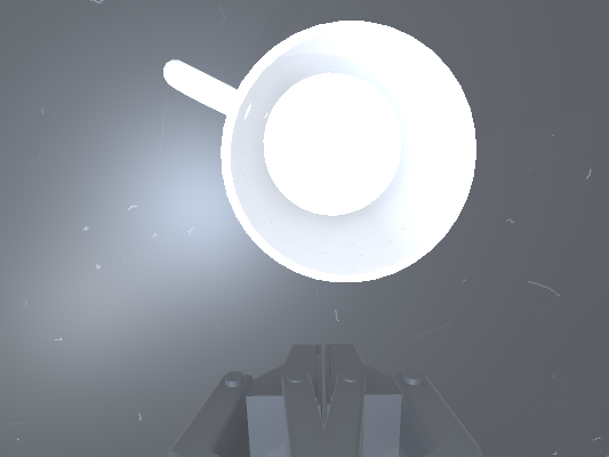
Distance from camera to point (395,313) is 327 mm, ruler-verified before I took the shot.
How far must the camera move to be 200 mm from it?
It works out to 127 mm.
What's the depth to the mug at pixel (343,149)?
The camera sees the mug at pixel (343,149) at a depth of 293 mm.
